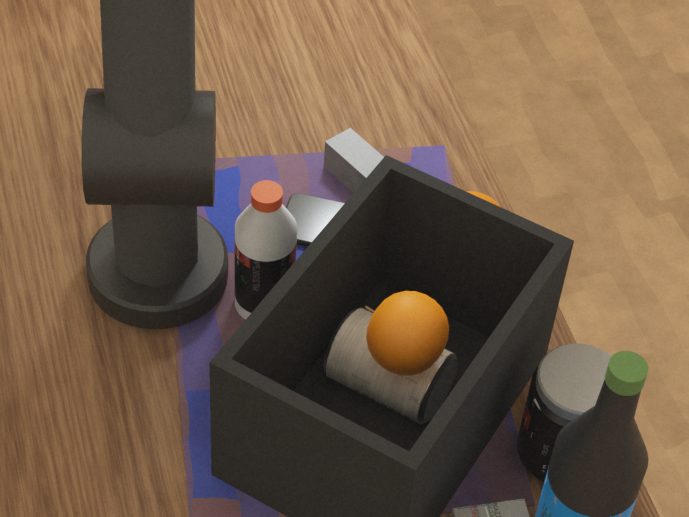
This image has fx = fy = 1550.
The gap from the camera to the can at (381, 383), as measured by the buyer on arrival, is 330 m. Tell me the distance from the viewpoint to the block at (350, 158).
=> Approximately 1.67 m.
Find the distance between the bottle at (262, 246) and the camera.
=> Approximately 1.47 m.
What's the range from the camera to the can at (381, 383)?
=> That 330 m doesn't fit this picture. I'd estimate 1.45 m.
